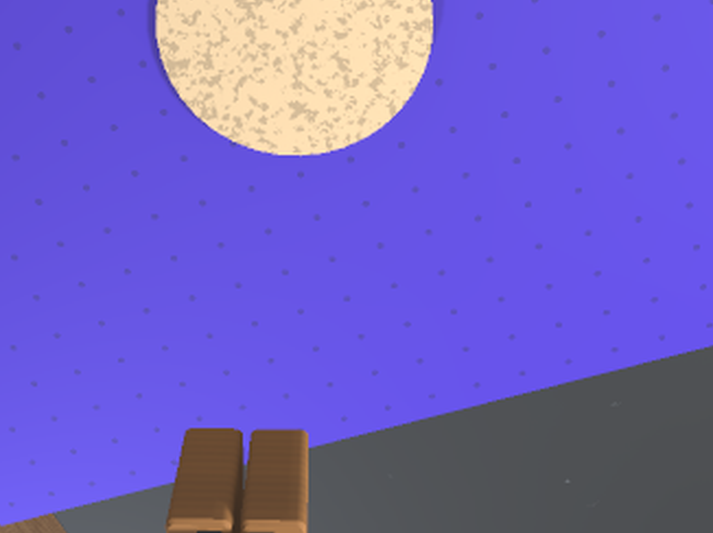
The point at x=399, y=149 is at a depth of 31.8 cm.
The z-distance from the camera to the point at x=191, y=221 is 33 cm.
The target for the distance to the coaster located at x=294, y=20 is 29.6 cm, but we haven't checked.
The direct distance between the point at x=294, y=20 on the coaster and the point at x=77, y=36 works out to 6.8 cm.
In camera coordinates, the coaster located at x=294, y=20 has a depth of 28.9 cm.
